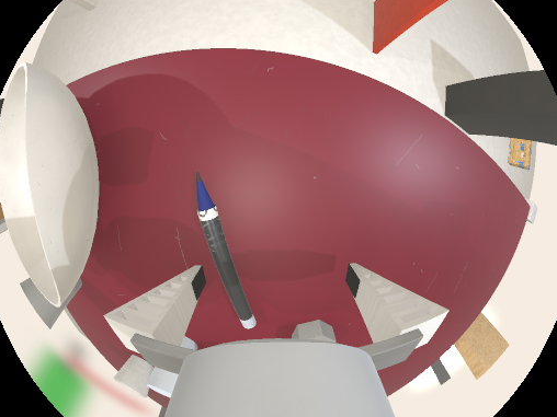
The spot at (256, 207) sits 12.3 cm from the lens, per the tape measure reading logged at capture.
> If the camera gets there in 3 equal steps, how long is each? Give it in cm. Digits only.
4.1
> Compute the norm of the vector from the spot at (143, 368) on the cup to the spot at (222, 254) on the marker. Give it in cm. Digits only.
38.4
